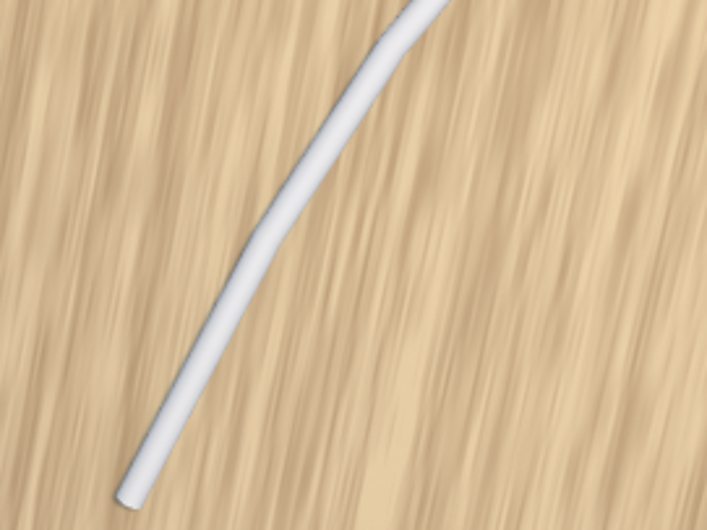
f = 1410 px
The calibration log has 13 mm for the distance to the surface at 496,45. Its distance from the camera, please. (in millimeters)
13 mm can't be right. It looks like about 271 mm.
